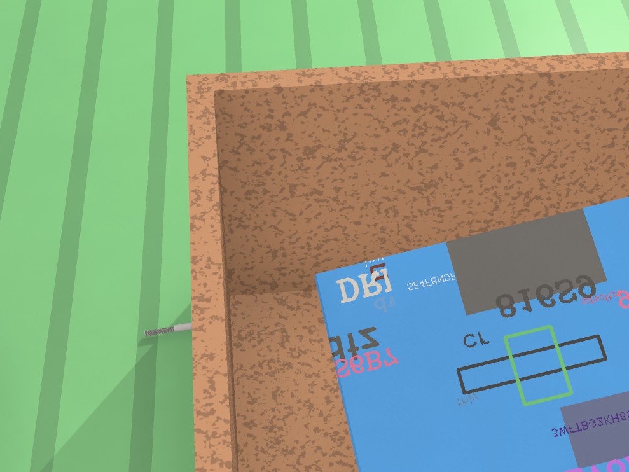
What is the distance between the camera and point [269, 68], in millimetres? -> Roughly 614 mm from the viewpoint.
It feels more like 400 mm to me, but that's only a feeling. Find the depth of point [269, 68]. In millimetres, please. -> 614 mm from the camera.
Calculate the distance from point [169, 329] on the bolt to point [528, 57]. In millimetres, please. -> ~190 mm
